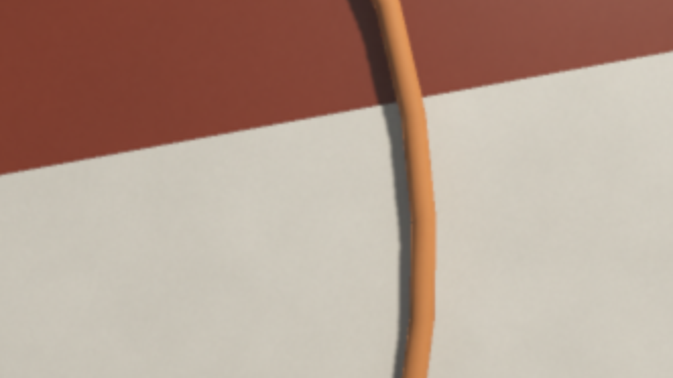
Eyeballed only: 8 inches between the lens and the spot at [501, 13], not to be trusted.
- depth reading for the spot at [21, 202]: 6.8 inches.
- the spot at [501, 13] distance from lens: 6.6 inches.
